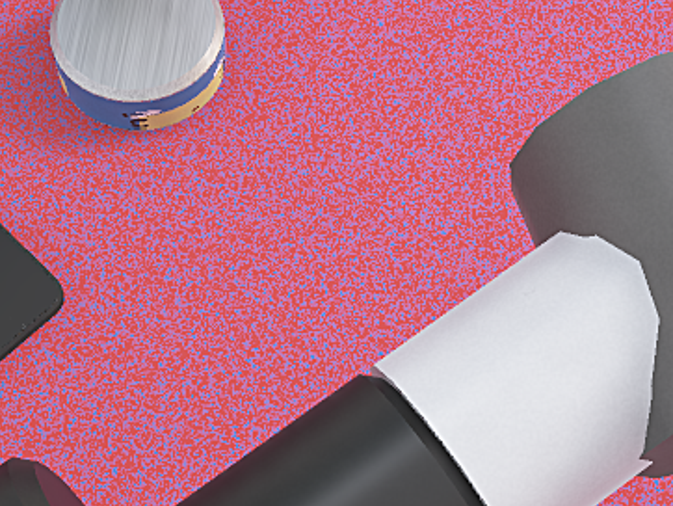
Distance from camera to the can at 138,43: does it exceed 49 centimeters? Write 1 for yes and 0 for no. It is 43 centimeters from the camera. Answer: 0
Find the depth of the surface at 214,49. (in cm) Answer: 43 centimeters.
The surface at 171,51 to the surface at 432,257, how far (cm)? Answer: It comes to 12 centimeters.
